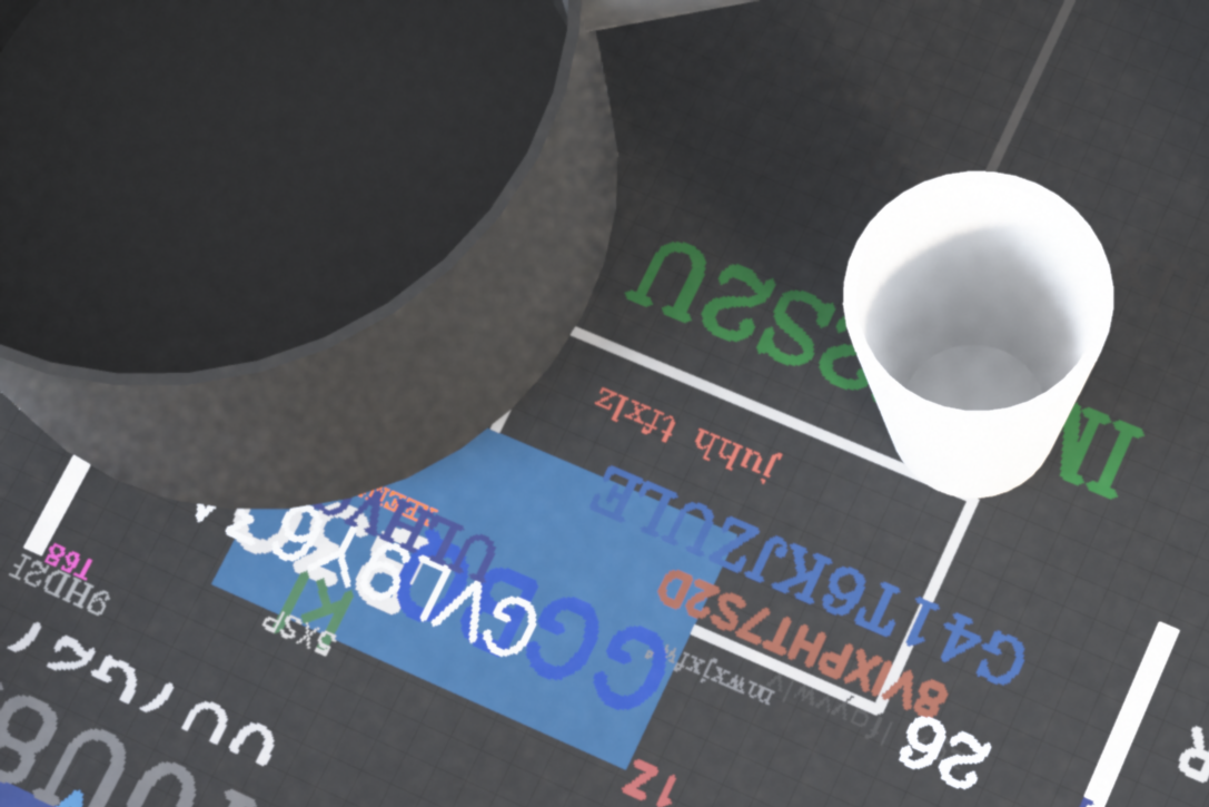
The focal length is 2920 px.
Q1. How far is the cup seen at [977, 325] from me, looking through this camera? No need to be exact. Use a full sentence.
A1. In camera coordinates, the cup seen at [977, 325] has a depth of 79 centimeters.

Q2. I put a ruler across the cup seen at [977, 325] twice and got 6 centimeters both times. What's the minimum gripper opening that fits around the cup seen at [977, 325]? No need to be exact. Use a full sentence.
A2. The span of the cup seen at [977, 325] from edge to edge is 6 centimeters.

